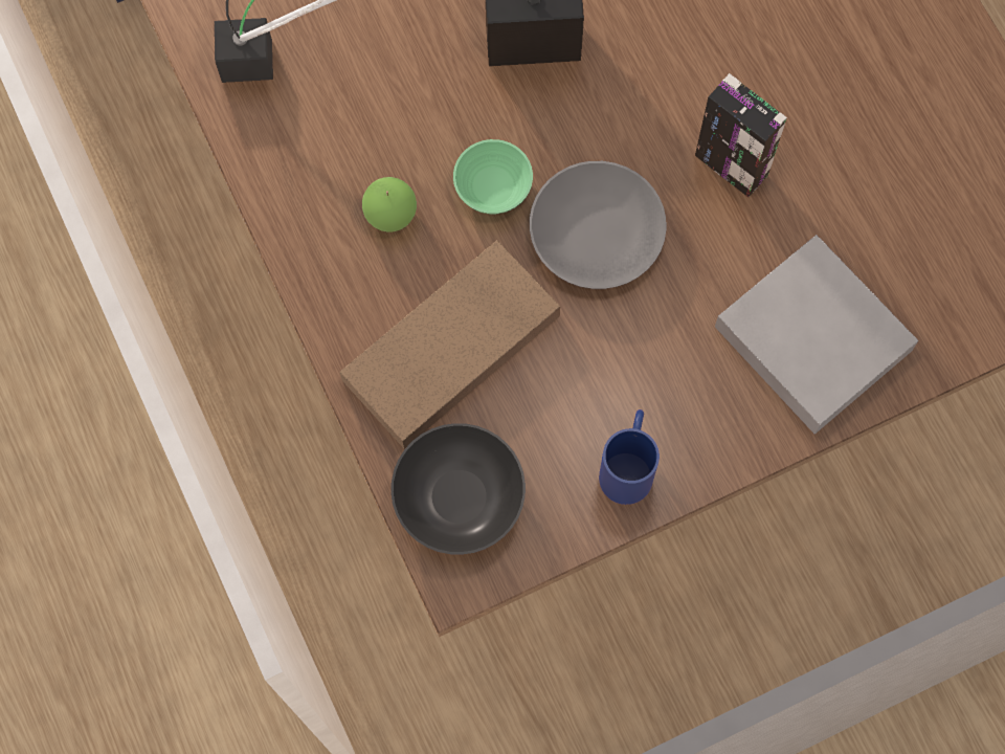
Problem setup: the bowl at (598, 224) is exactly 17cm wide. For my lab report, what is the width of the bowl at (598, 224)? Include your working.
True size ≈ 17.0 cm (given)
So the width is 17.0 cm.
